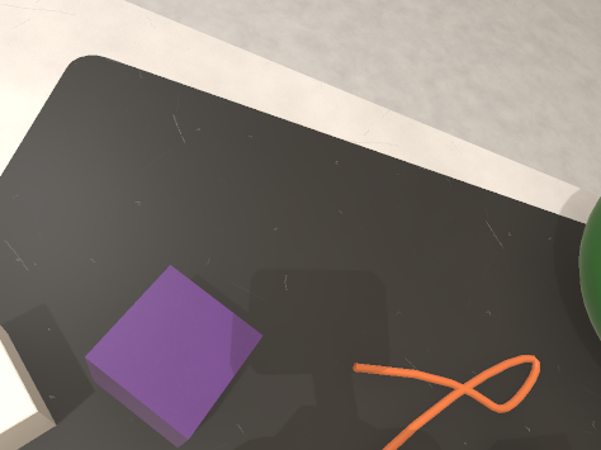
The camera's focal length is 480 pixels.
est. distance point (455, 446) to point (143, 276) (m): 0.158
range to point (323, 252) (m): 0.242
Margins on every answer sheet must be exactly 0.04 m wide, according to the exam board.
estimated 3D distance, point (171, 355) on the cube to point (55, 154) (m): 0.125
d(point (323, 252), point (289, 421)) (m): 0.082
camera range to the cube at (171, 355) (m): 0.156
